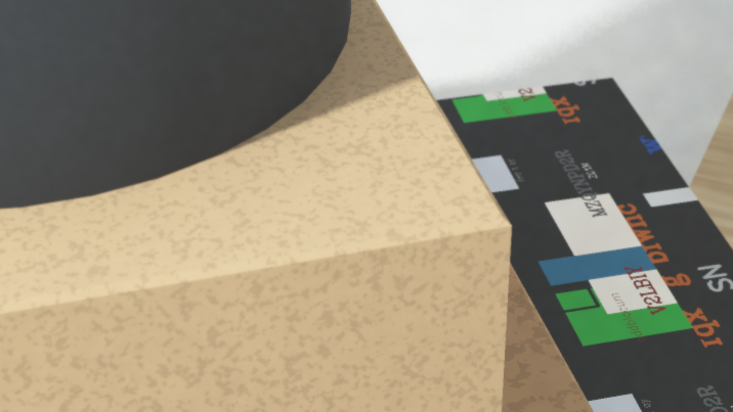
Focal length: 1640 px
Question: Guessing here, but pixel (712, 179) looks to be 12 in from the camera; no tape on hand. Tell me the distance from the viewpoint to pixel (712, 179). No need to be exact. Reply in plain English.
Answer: Relative to the camera, pixel (712, 179) sits at a depth of 13 in.

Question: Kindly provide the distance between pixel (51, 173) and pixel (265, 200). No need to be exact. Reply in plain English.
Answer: Between pixel (51, 173) and pixel (265, 200), the distance is 1 in.

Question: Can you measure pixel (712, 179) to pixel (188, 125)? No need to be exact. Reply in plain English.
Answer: In the real scene, pixel (712, 179) and pixel (188, 125) are separated by 7 in, point to point.

